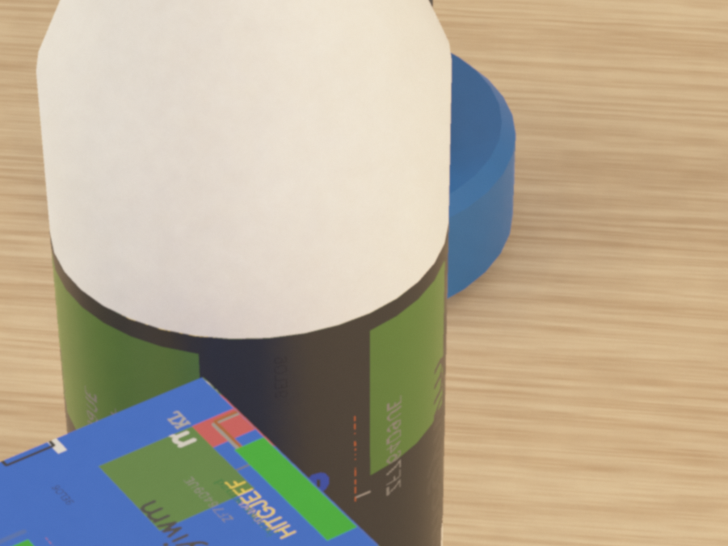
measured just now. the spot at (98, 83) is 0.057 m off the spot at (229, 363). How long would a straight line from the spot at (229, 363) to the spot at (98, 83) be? 0.057 m
